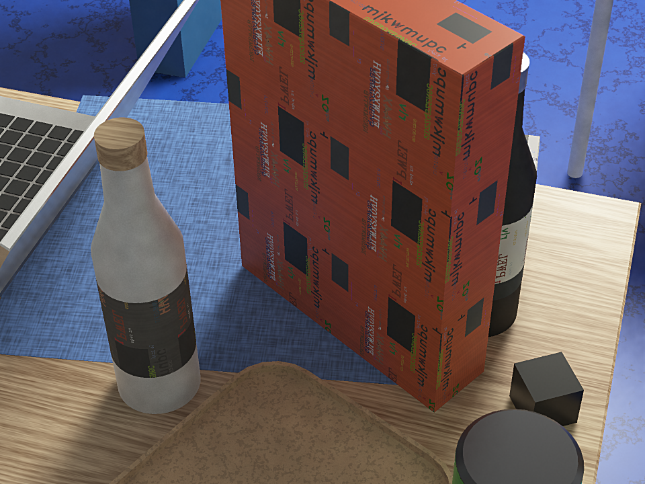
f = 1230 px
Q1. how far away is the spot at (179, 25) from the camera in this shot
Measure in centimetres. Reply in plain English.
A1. 93.7 cm or so.

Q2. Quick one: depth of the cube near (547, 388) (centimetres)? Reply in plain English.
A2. Depth: 84 cm.

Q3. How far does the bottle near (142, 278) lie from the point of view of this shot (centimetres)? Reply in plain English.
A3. The bottle near (142, 278) sits about 77.8 cm away.

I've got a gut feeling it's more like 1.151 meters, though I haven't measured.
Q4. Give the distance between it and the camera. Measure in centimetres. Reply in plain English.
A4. Somewhere near 77.8 cm.

